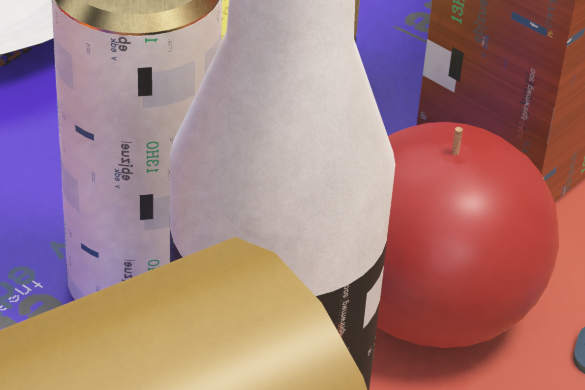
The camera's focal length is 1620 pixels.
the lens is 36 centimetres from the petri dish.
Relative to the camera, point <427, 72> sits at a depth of 62.6 centimetres.
